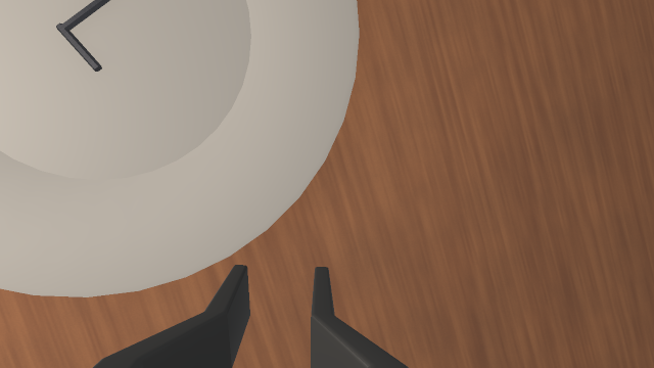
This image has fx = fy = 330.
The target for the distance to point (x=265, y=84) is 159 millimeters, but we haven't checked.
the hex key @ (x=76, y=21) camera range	162 millimeters
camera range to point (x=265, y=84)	174 millimeters
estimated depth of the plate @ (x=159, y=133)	172 millimeters
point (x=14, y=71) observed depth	162 millimeters
